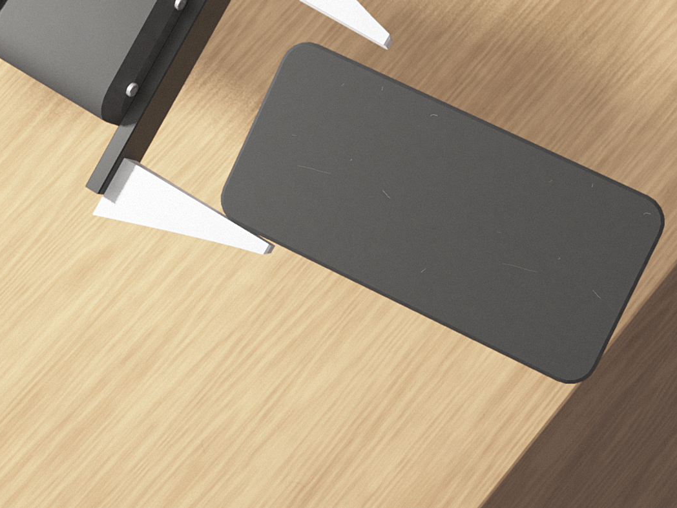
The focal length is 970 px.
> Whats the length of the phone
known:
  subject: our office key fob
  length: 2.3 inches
5.6 inches.
